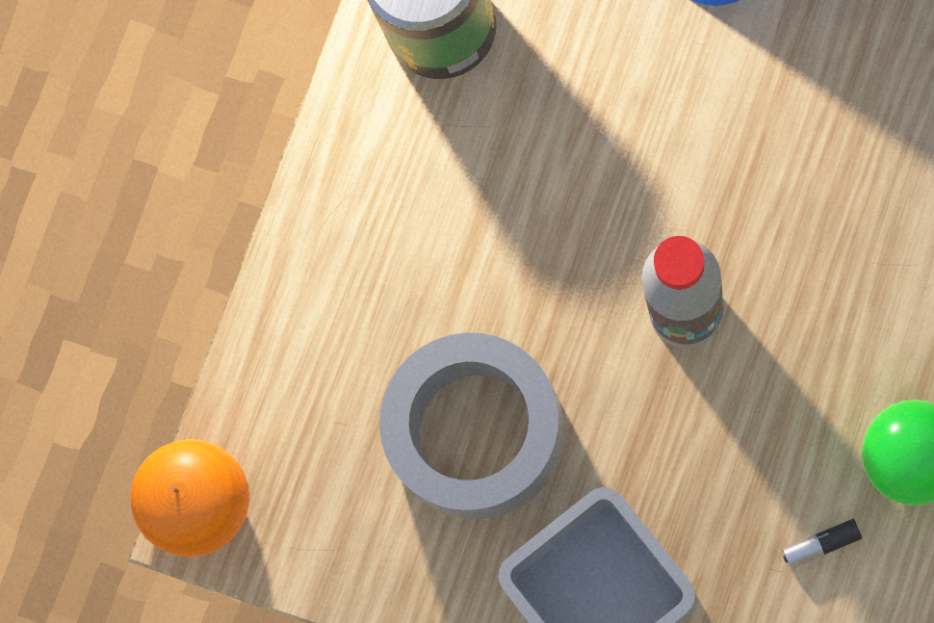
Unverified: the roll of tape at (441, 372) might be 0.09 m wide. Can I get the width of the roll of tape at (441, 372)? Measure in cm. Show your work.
Depth ~ 150.1 cm
Opposite edges: (391, 466), (551, 386)
Size in the image = sqrt((551 - 391)**2 + (466 - 386)**2) = 179 px
Focal length ~ 2380 px
Physical size = depth * size in the image / focal length = 150.1 * 179 / 2380 = 11.3 cm
